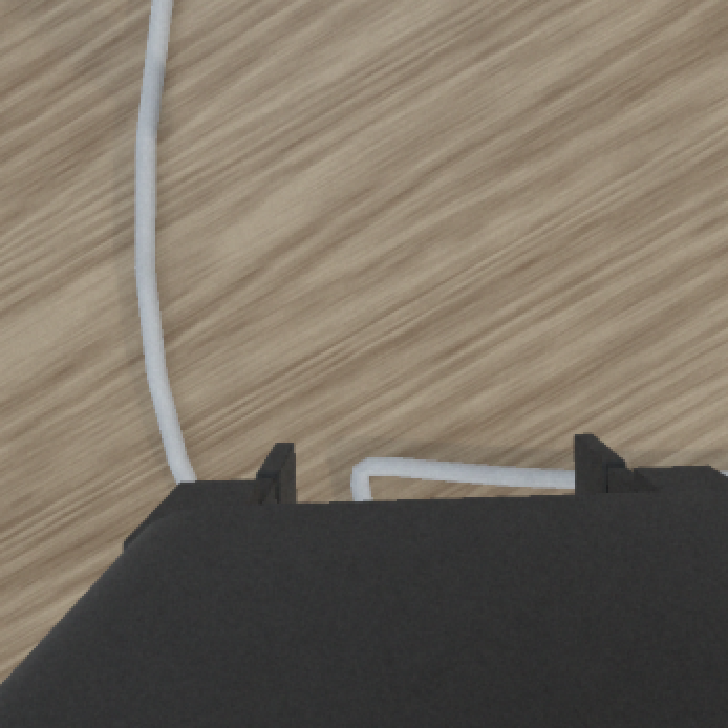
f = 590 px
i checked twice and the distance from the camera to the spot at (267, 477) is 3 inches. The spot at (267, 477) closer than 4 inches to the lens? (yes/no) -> Yes.
